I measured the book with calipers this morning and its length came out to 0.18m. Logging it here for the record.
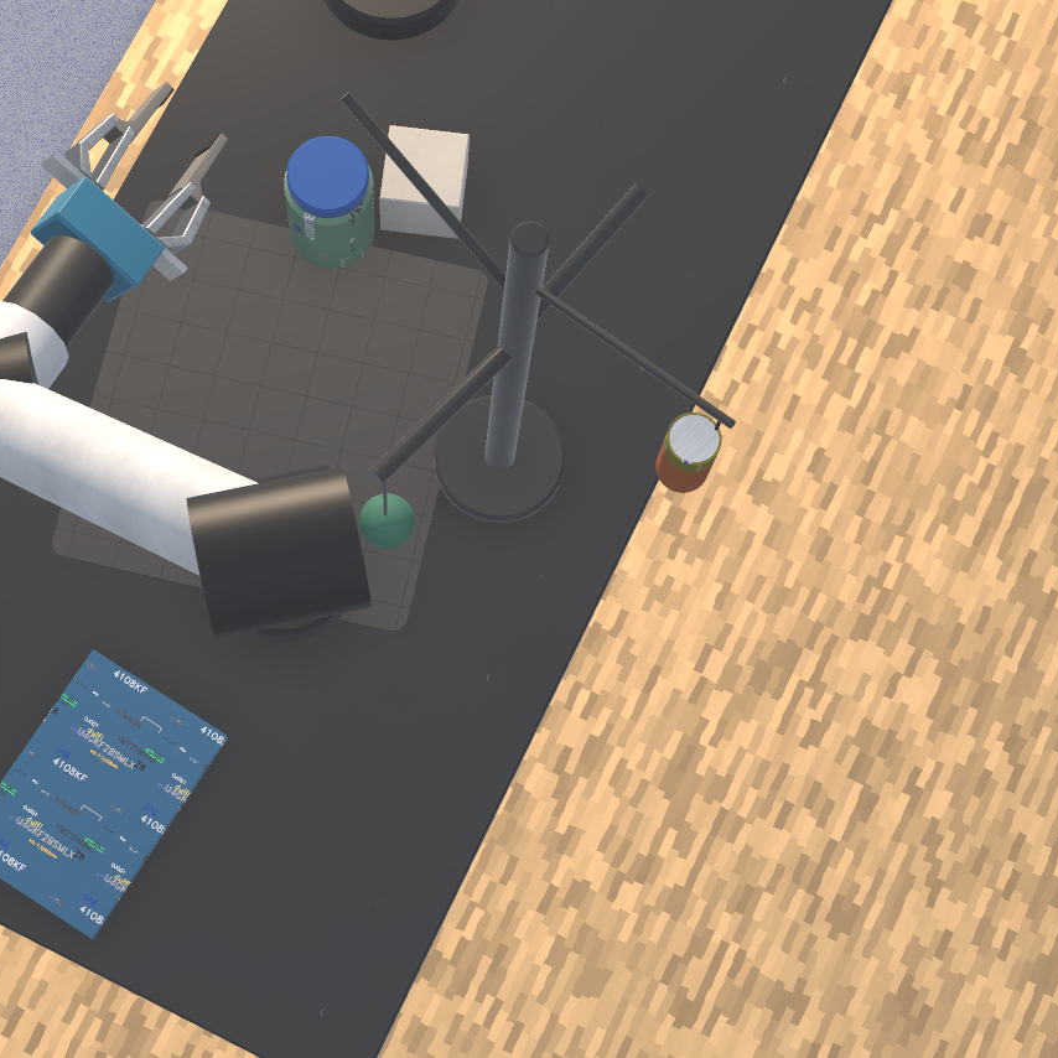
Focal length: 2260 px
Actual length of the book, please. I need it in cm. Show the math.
Actual size ≈ 18.0 cm (your figure)
Answer: 18.0 cm
